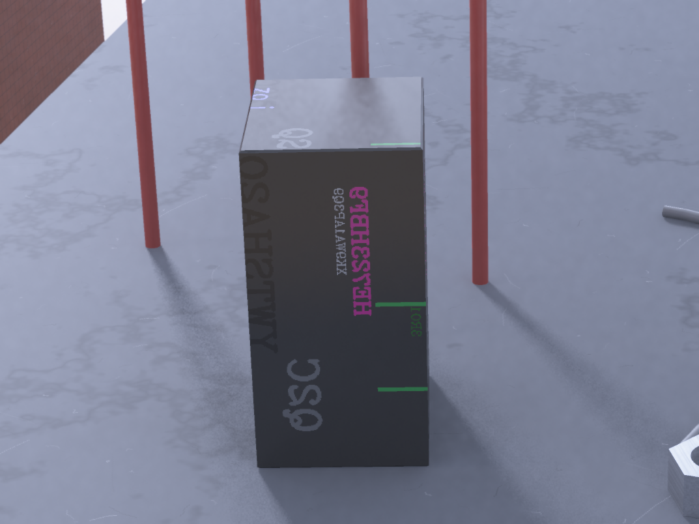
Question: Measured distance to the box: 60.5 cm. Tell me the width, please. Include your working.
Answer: Distance from the camera = 60.5 cm, as given
Edges: (246, 274), (427, 271)
Size in pixels = √((427 − 246)² + (274 − 271)²) = 181 px
Focal length ≈ 2100 px
True size = distance from the camera × size in pixels ÷ focal length = 60.5 × 181 ÷ 2100 = 5.2 cm
